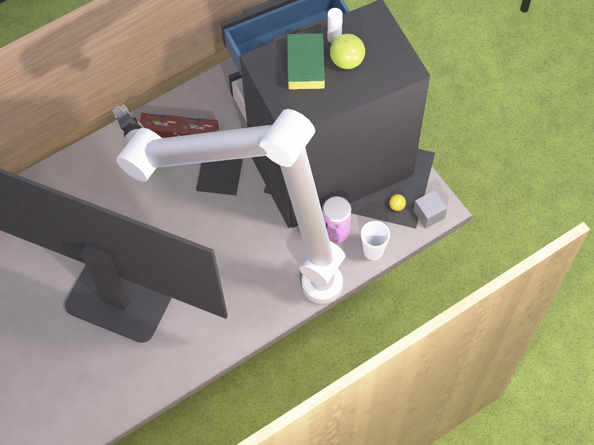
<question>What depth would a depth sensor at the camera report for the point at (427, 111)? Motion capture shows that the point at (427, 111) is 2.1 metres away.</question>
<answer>According to the information above, 2.1 metres.</answer>
